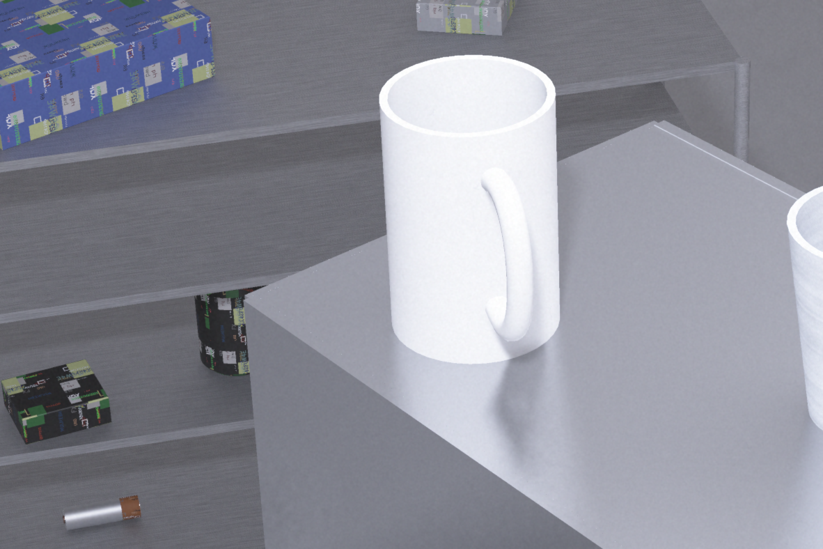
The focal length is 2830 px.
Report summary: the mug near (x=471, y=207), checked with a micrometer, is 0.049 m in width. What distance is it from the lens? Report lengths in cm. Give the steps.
Physical span ~ 4.9 cm (as stated)
Edges: (386, 211), (557, 207)
Span in the image = sqrt((557 - 386)**2 + (211 - 207)**2) = 171 px
Depth = focal length * physical span / span in the image = 2830 * 4.9 / 171 = 81.1 cm
